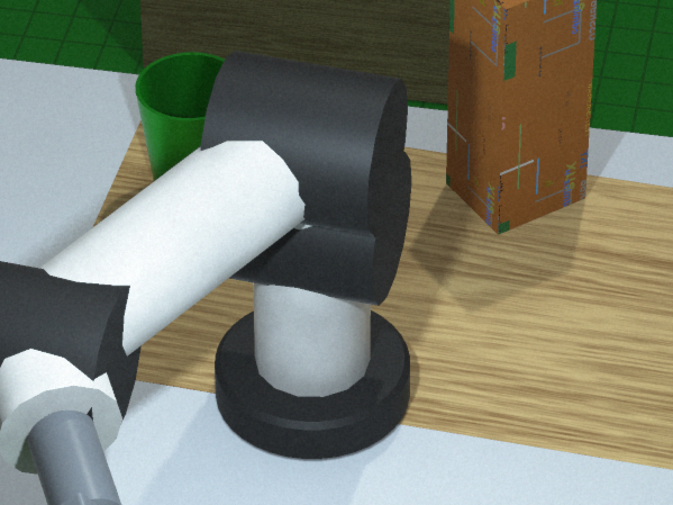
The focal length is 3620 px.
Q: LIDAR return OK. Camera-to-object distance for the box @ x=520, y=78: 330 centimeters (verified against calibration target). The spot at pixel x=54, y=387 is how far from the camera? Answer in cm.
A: ~284 centimeters
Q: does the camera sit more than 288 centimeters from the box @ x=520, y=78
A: yes
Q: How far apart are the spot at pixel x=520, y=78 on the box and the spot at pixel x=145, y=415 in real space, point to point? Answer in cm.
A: ~46 centimeters
